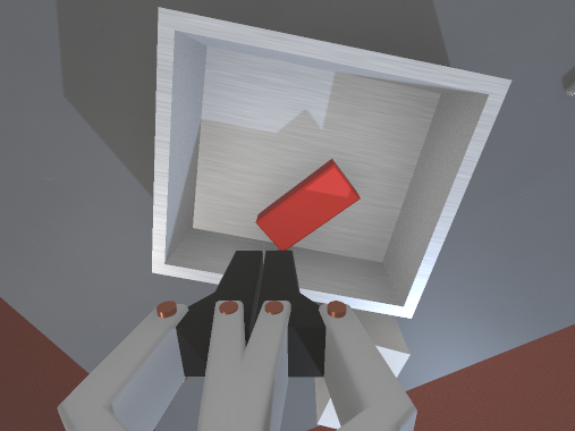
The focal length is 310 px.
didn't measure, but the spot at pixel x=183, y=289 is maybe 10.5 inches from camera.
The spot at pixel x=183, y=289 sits 9.6 inches from the camera.
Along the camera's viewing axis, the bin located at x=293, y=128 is 7.6 inches out.
